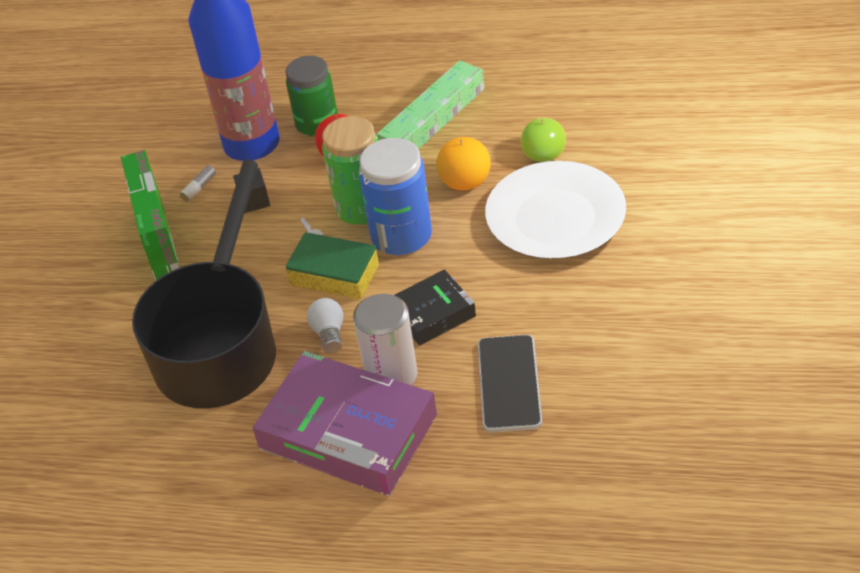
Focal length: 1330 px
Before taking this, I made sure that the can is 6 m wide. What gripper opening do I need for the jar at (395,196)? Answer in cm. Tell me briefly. Just about 8cm.
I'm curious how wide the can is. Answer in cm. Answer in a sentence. 6 m can't be right. It looks like about 6cm.
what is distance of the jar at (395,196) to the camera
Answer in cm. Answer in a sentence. The depth is 173cm.
